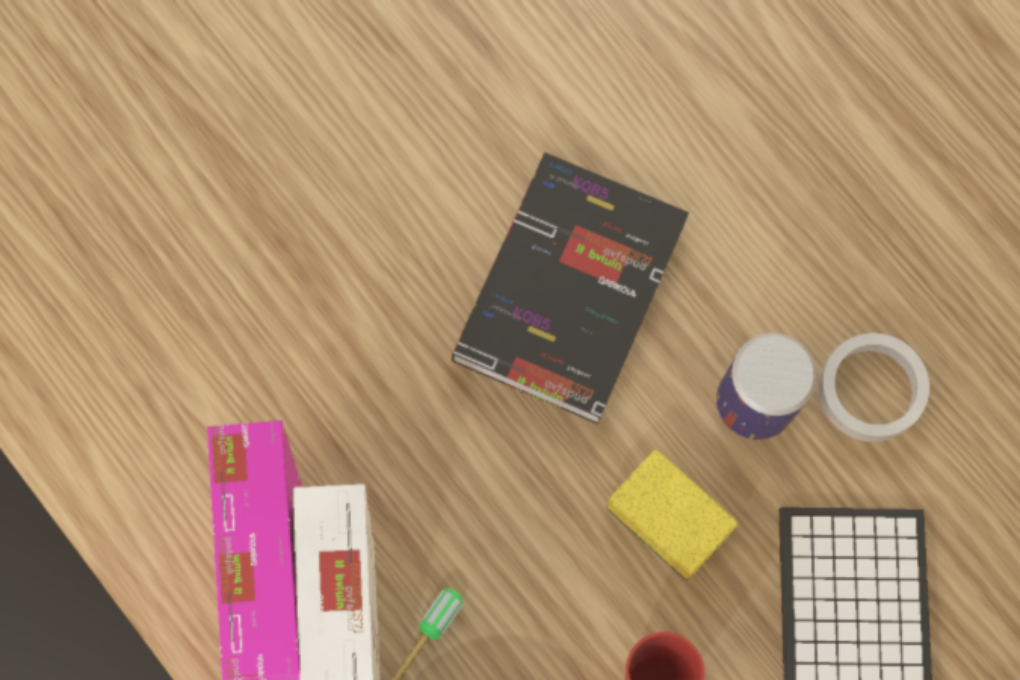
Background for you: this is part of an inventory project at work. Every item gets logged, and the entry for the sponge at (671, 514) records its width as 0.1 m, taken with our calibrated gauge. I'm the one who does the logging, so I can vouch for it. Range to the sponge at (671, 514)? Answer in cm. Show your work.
Real size = 10.0 cm (given)
Edge pixels: (630, 477), (712, 551)
Apparent size = √((712 - 630)² + (551 - 477)²) = 110 px
Focal length ≈ 2020 px
Depth = focal length × real size / apparent size = 2020 × 10.0 / 110 = 183.6 cm
